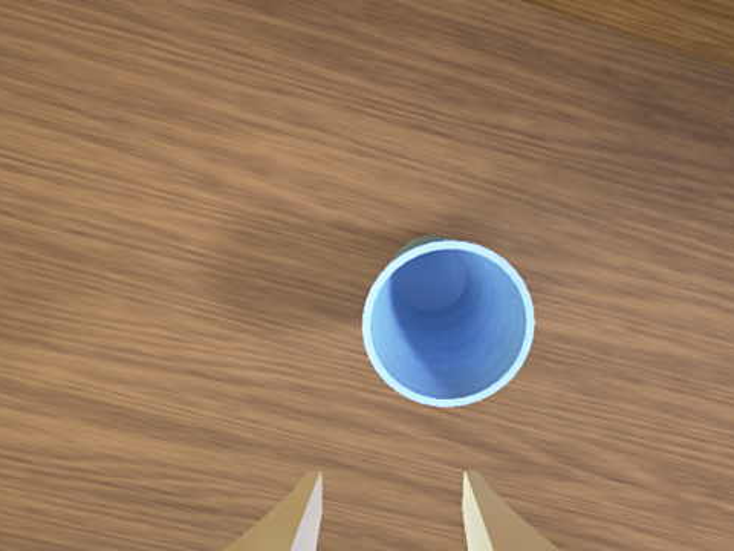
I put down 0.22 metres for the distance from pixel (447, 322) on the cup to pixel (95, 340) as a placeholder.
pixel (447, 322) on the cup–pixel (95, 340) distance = 0.217 metres.
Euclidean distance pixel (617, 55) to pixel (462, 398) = 0.214 metres.
